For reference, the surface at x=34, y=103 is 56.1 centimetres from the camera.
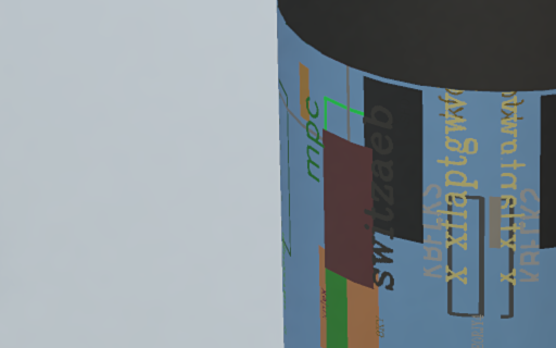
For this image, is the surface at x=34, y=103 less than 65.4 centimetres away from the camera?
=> Yes.
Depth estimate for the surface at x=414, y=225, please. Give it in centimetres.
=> Around 40.8 centimetres.
